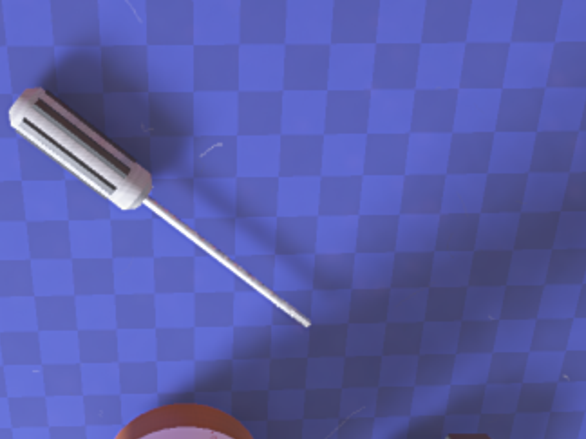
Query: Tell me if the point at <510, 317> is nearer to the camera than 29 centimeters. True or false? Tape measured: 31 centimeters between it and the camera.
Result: False.
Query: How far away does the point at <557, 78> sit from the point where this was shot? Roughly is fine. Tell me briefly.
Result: 27 centimeters.
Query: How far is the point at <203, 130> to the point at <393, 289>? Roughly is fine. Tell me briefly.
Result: I get 11 centimeters.
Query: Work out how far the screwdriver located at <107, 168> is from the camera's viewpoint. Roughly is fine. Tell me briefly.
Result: It's 23 centimeters away.
